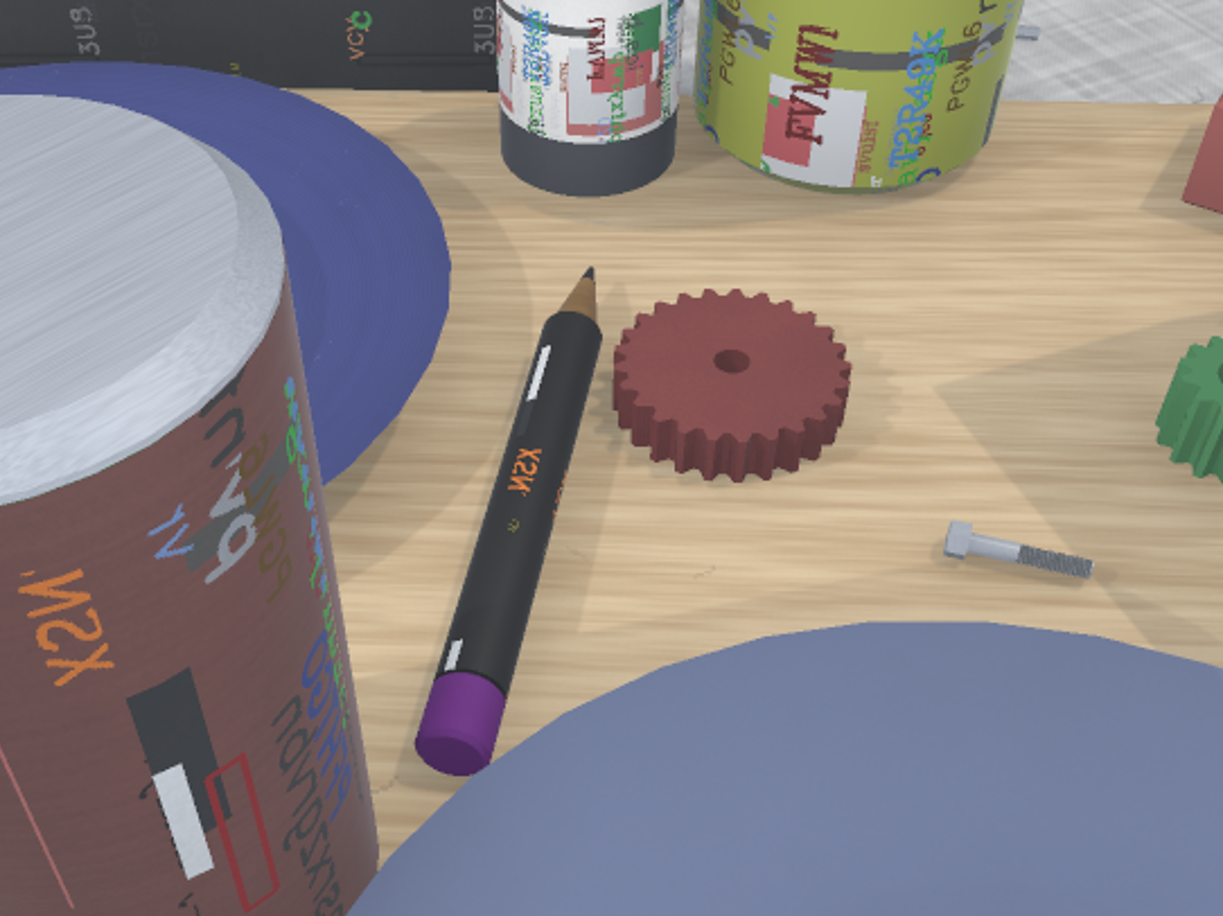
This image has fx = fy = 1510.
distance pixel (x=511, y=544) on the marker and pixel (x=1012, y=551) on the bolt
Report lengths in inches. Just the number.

3.7

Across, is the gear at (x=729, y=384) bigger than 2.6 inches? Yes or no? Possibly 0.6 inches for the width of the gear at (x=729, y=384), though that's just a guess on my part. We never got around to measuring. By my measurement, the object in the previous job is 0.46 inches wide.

no

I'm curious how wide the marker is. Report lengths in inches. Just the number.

0.5

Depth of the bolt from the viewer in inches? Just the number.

11

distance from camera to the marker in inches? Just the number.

10.6

